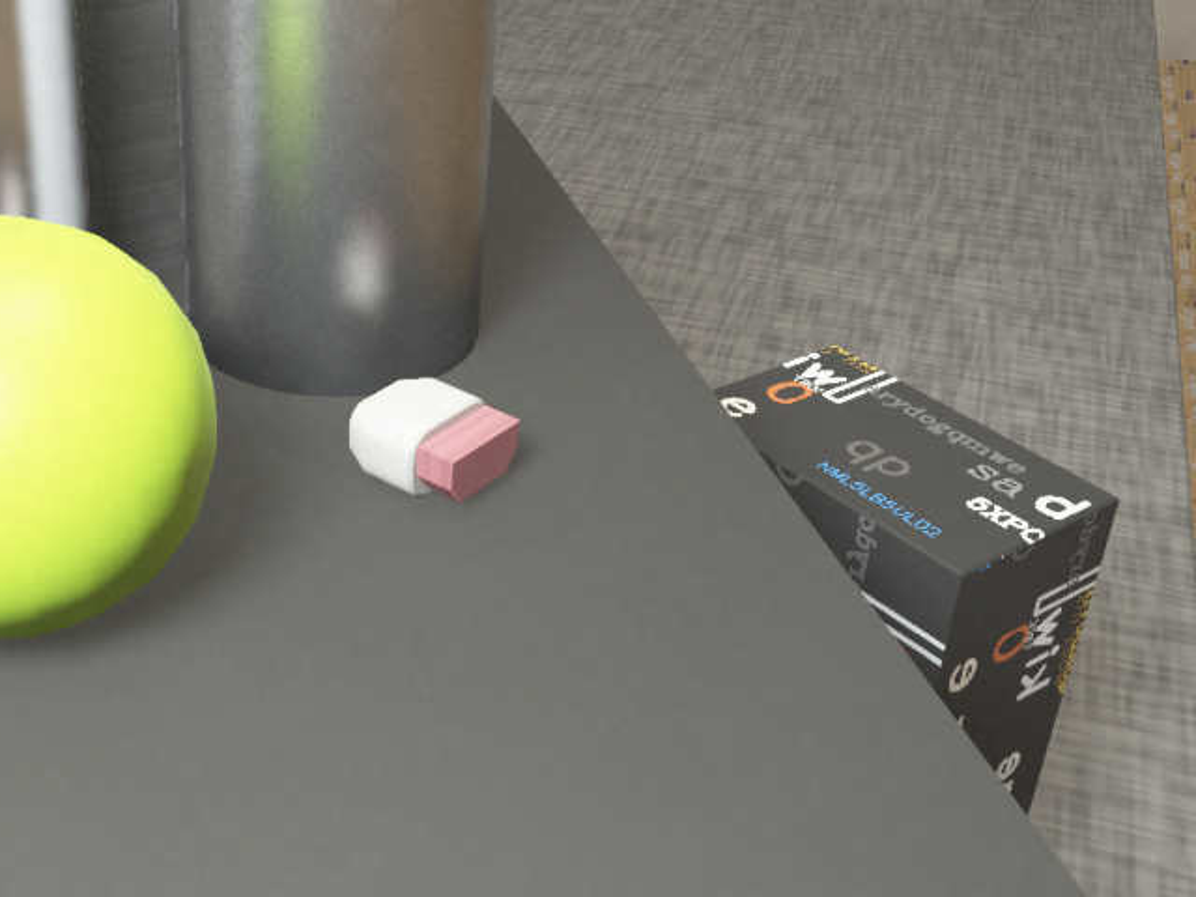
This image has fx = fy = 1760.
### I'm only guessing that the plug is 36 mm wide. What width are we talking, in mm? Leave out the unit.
32

